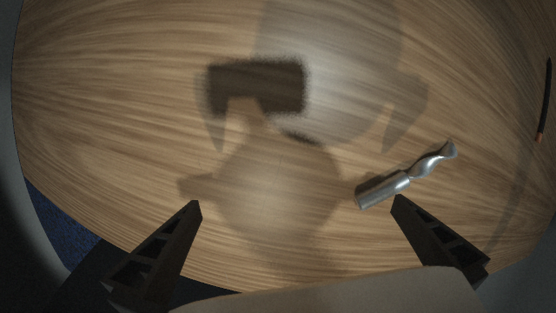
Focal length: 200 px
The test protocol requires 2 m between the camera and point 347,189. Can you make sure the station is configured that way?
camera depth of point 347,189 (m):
0.133
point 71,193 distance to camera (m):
0.151
